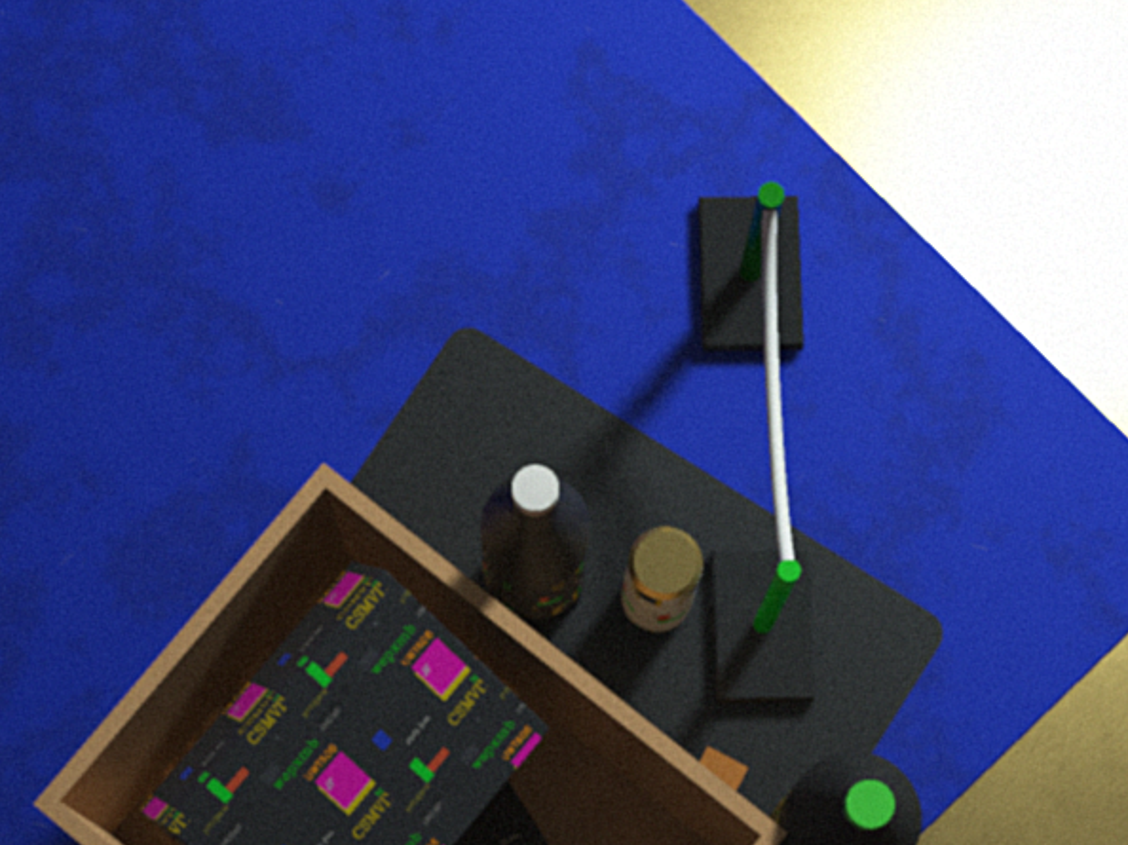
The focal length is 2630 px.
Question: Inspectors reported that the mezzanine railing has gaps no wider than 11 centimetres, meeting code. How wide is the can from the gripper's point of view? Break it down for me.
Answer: Depth ~ 186.3 cm
Opposite edges: (626, 567), (693, 590)
Size in the image = sqrt((693 - 626)**2 + (590 - 567)**2) = 71 px
True size = depth * size in the image / focal length = 186.3 * 71 / 2630 = 5.0 cm
